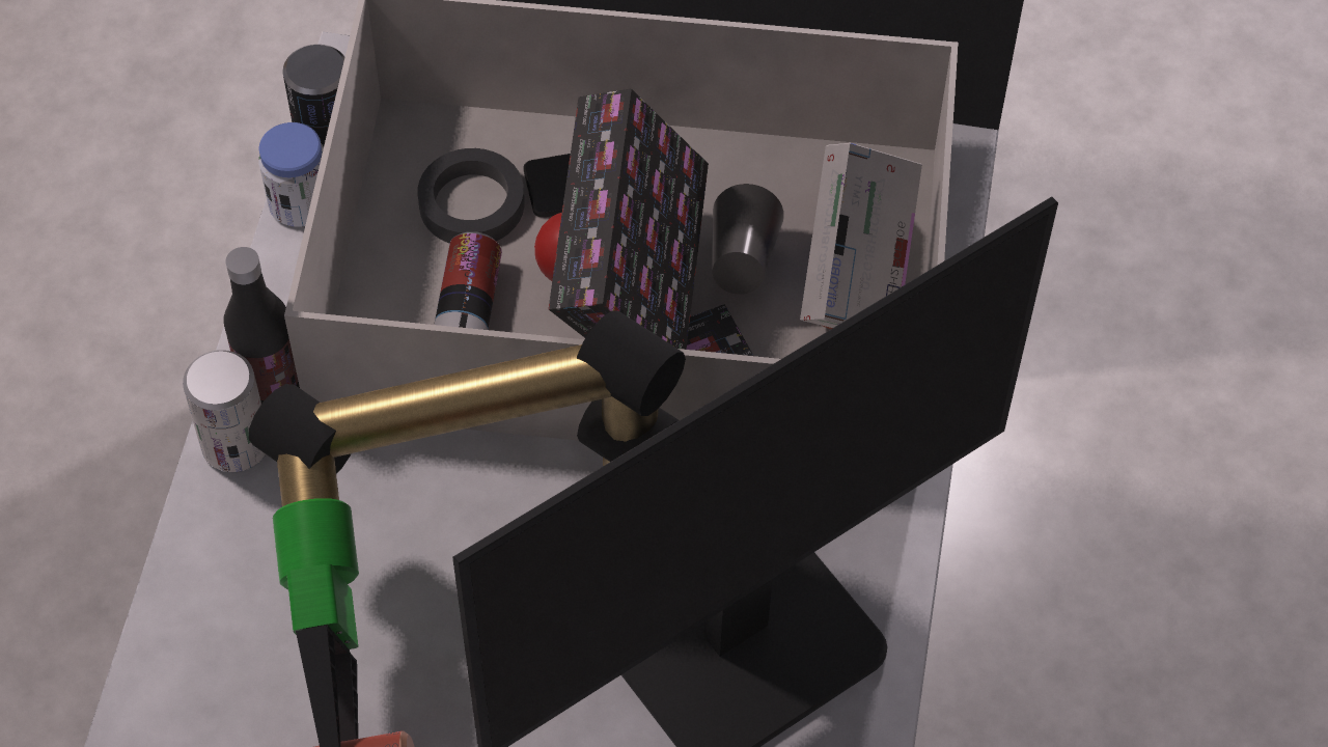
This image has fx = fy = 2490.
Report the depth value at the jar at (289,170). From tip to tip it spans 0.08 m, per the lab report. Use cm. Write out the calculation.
True span = 8.0 cm (given)
Edges: (274, 217), (296, 122)
Apparent span = sqrt((296 - 274)**2 + (217 - 122)**2) = 98 px
Depth = focal length * true span / apparent span = 2490 * 8.0 / 98 = 203.3 cm
